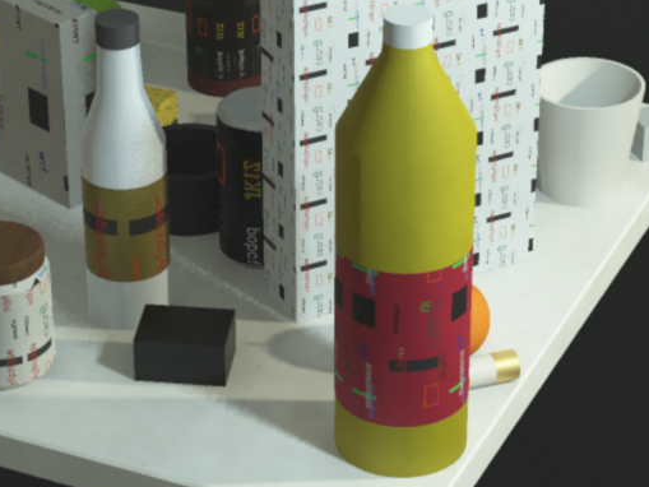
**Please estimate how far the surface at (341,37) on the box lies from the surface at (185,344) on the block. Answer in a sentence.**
It's about 0.23 metres.

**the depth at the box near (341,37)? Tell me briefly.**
Somewhere near 1.71 metres.

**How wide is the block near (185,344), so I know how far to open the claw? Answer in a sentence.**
I'd put it at 0.07 metres.

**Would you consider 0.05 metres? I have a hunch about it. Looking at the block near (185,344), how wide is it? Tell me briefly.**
0.07 metres, roughly.

